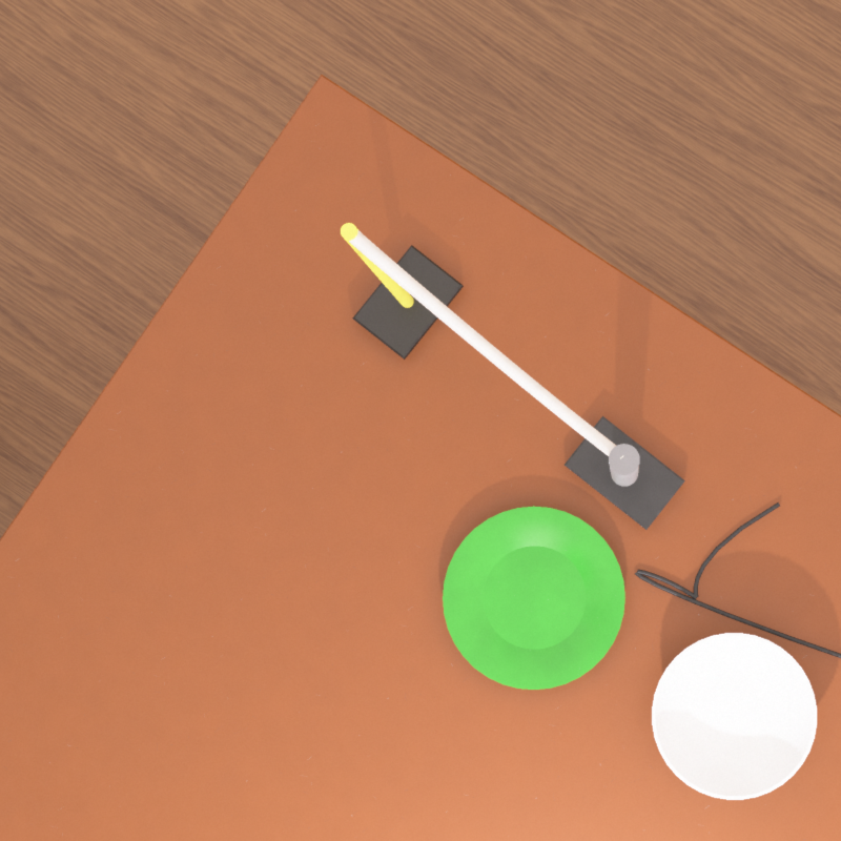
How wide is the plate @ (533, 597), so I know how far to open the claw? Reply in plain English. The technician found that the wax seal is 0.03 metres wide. In reality, the plate @ (533, 597) is 0.18 metres wide.
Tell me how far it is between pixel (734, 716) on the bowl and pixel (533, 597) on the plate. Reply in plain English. The distance from pixel (734, 716) on the bowl to pixel (533, 597) on the plate is 0.24 metres.
